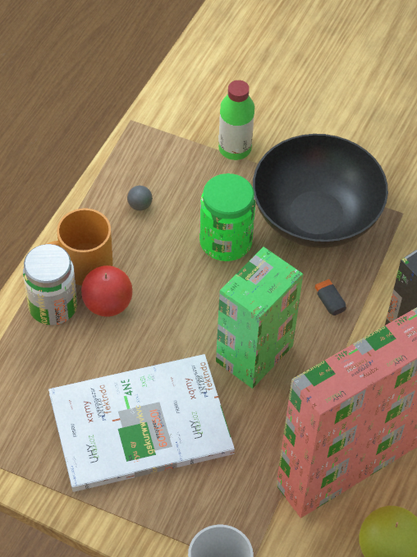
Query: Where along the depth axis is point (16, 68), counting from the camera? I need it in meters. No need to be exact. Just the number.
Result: 3.2
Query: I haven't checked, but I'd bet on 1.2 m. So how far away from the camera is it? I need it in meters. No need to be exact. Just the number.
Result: 3.2
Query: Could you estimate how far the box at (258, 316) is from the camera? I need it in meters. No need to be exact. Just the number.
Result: 1.7
